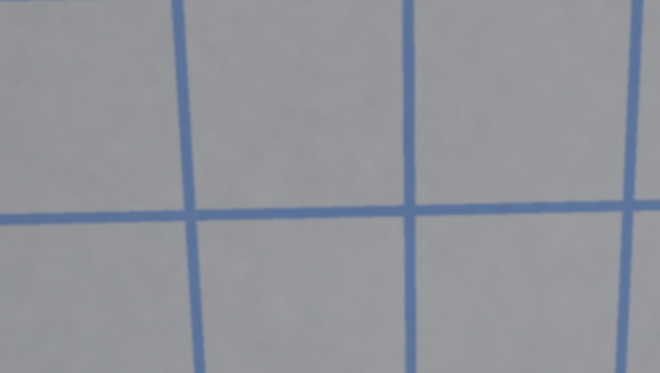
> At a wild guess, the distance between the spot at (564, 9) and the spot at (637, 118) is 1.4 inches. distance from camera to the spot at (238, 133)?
Roughly 9.4 inches.
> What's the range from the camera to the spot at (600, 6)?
Roughly 9.1 inches.
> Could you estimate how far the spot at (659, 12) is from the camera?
Roughly 9.1 inches.
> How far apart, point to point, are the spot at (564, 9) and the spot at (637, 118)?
Roughly 1.2 inches.
